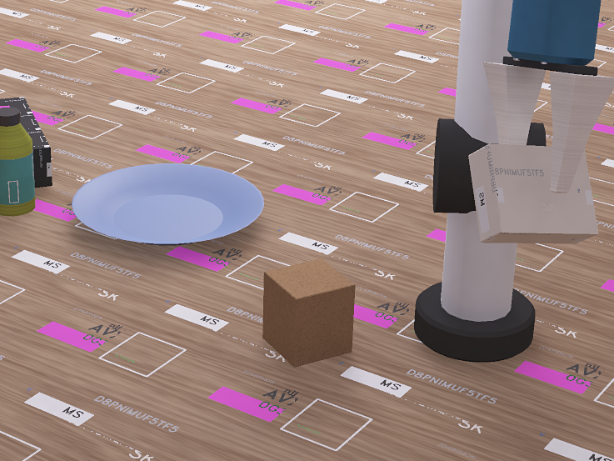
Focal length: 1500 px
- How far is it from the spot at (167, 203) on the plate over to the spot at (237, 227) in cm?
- The distance is about 13cm.
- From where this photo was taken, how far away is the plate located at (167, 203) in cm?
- Estimated at 183.1cm.
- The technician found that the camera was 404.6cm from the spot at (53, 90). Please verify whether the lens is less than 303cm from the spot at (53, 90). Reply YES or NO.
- NO
